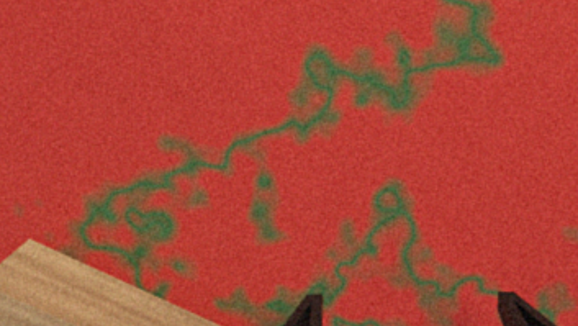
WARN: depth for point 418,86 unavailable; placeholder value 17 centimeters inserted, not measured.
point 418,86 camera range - 12 centimeters.
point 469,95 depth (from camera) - 12 centimeters.
